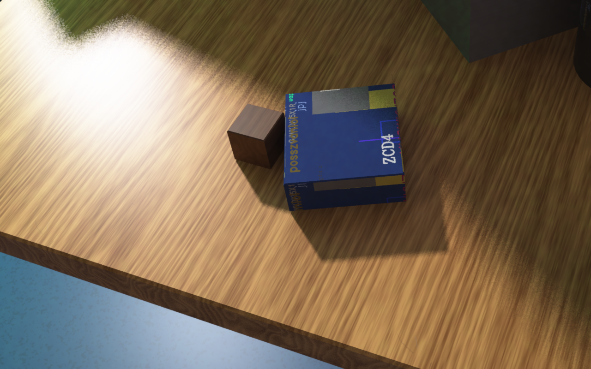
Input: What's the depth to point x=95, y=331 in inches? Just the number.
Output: 57.8
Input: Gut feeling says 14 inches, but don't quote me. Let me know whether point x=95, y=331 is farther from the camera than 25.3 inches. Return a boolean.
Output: True
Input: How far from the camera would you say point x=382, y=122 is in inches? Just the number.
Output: 21.6
